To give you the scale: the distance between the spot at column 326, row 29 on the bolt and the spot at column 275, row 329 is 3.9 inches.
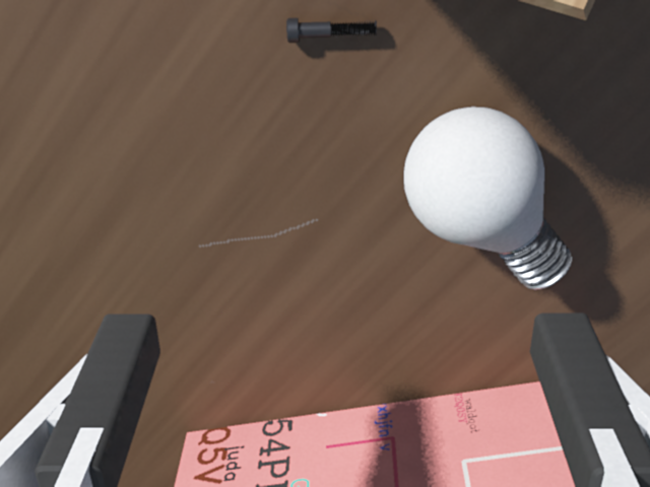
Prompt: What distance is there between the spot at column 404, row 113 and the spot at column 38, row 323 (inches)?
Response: 5.3

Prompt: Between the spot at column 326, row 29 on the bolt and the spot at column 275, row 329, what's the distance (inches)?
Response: 3.9

